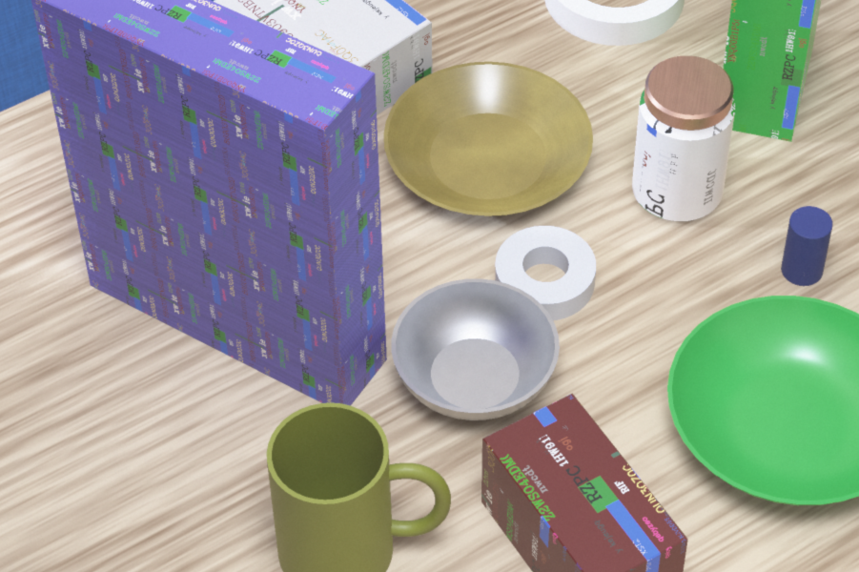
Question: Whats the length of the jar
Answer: ~0.12 m

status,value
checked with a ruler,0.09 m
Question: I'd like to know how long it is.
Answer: 0.09 m

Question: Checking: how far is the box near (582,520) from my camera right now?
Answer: ~0.98 m

